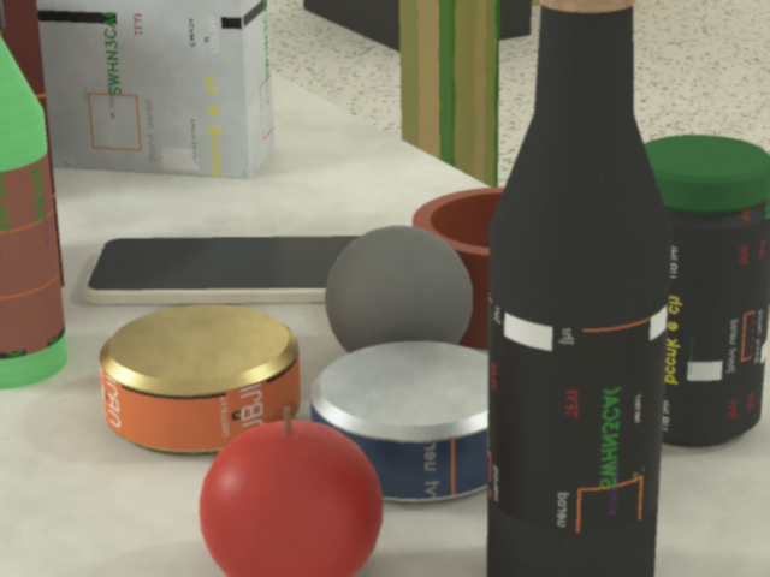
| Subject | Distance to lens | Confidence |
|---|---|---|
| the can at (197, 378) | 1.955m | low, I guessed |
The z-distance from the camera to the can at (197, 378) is 0.701m.
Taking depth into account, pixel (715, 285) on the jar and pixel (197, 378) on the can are 0.211m apart.
